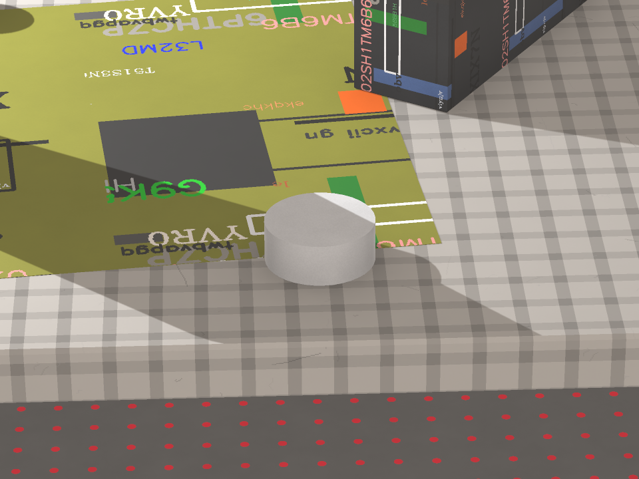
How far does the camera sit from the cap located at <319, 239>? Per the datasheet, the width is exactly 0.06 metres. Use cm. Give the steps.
True size = 6.0 cm, as given
Edges: (264, 239), (375, 239)
Apparent size = 375 - 264 = 111 px
Focal length ≈ 2970 px
Depth = focal length * true size / apparent size = 2970 * 6.0 / 111 = 160.5 cm
